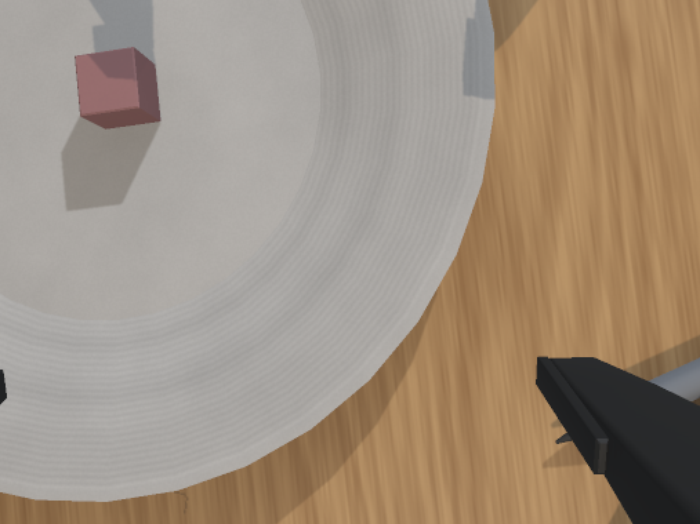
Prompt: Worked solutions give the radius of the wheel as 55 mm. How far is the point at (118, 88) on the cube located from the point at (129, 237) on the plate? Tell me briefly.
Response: Around 46 mm, point to point.

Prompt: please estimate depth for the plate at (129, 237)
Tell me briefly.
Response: Maybe 239 mm.

